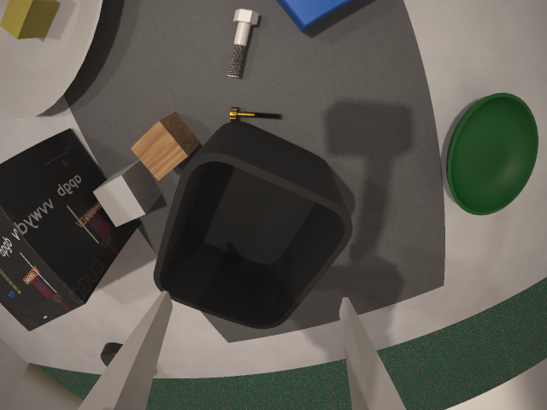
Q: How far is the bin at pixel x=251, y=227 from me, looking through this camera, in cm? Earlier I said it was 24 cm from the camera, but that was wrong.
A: 21.6
